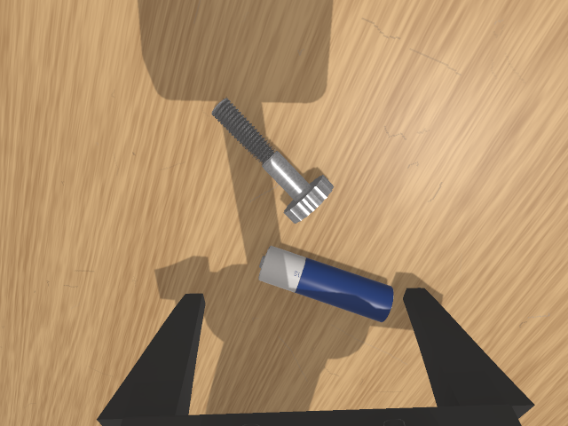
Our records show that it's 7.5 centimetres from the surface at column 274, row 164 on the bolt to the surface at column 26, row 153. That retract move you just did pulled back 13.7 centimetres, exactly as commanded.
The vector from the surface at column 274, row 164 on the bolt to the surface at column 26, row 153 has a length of 7.5 centimetres.
